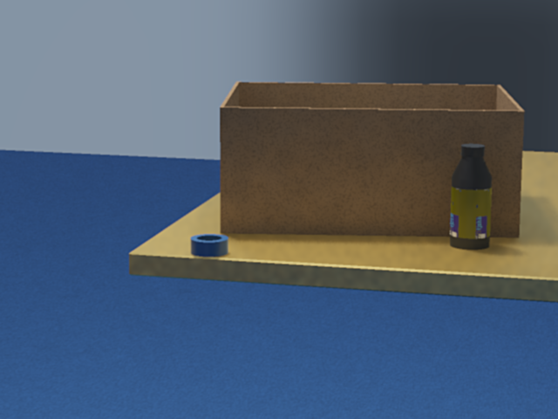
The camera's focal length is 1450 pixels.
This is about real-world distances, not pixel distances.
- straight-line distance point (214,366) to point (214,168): 9.6 ft
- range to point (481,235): 6.1 ft
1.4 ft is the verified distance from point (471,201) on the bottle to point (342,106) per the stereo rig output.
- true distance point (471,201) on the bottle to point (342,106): 1.4 ft
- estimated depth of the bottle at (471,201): 6.2 ft
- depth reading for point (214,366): 12.4 ft
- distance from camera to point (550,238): 6.5 ft
